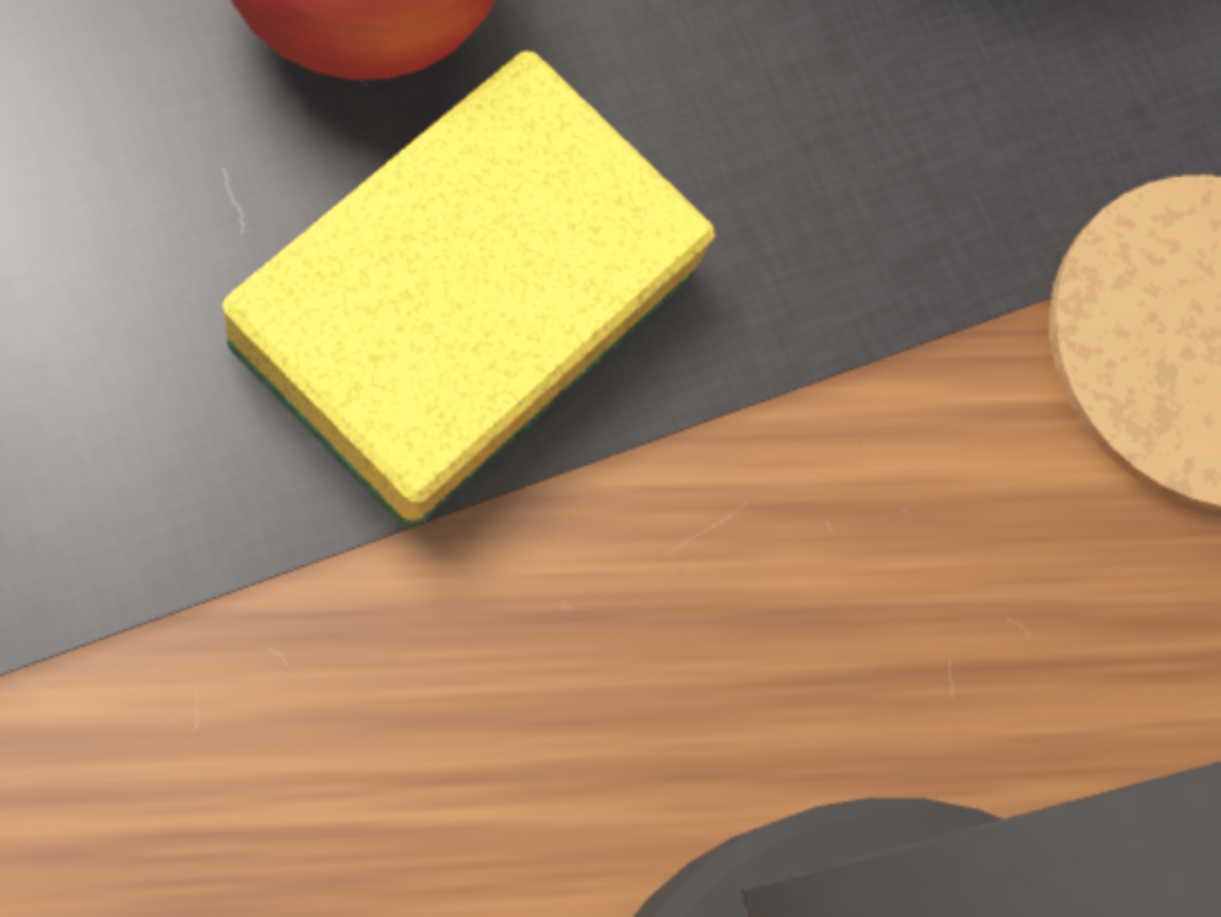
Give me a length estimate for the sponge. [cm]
9.5 centimetres.
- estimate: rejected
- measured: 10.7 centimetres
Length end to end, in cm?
10.7 centimetres.
